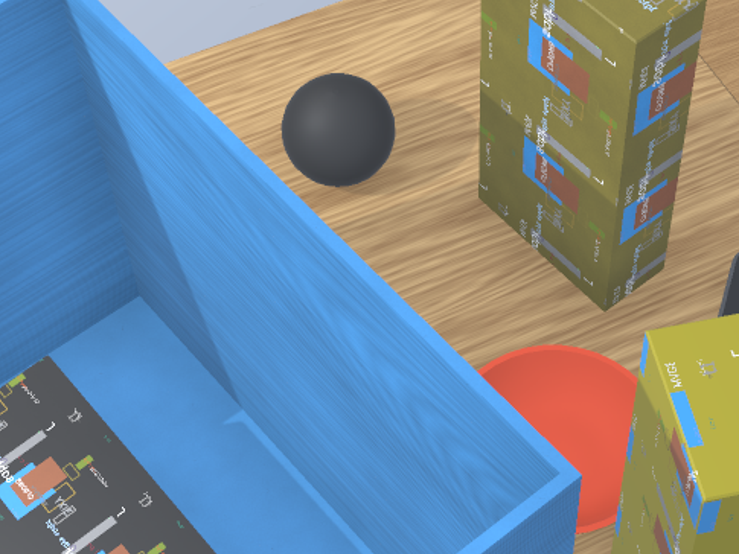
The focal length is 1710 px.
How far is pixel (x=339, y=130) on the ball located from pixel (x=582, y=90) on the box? 0.153m
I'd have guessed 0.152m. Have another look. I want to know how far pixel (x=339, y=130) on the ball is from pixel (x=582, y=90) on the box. 0.153m
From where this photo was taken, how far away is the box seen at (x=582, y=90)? 0.729m
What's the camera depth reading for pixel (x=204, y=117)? 0.621m
